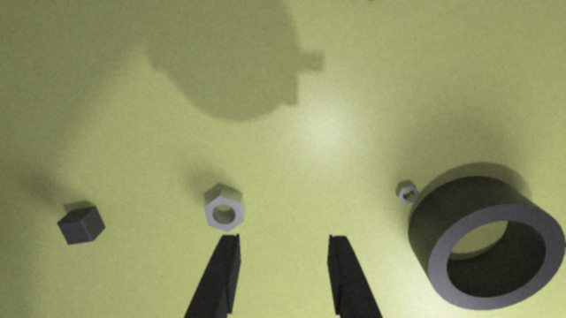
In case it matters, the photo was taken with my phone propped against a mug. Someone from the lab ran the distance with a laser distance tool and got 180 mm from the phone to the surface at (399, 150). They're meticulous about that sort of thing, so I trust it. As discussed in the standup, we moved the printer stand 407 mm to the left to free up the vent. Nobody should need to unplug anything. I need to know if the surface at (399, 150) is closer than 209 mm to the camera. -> yes
